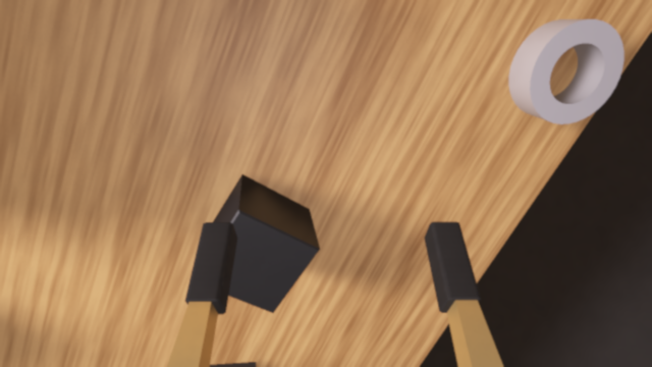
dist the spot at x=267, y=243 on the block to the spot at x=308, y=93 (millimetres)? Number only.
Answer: 82
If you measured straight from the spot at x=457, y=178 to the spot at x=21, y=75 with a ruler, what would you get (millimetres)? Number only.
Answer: 241
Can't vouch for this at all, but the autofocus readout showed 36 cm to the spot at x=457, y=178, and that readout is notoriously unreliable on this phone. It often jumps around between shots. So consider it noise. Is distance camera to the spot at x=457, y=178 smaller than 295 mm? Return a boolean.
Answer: true
